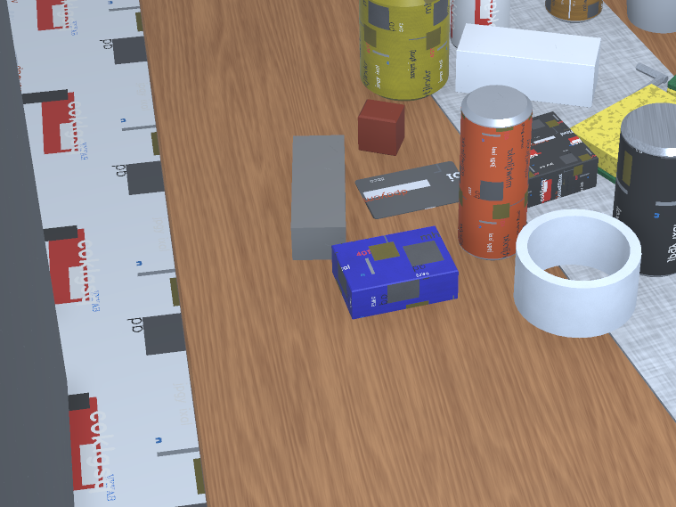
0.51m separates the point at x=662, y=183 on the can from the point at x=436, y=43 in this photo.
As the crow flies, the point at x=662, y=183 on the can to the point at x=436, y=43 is 0.51m.
